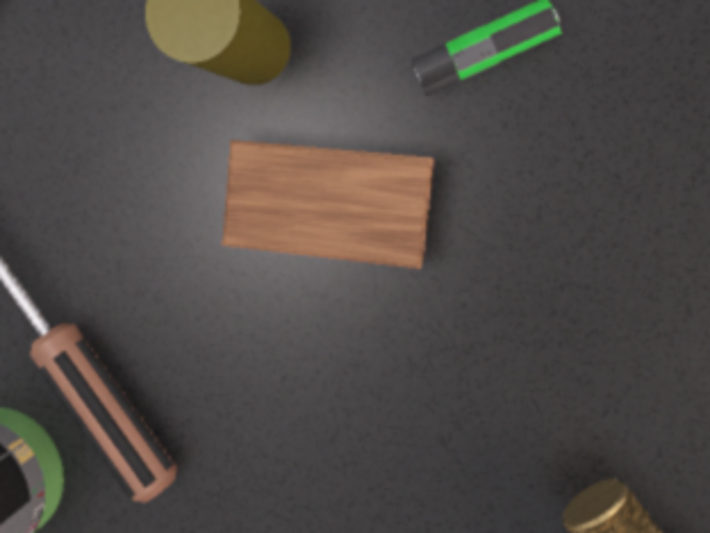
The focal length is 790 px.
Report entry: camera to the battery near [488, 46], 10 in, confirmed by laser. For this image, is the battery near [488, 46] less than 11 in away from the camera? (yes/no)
Yes.
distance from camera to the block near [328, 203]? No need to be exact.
Depth: 10 in.
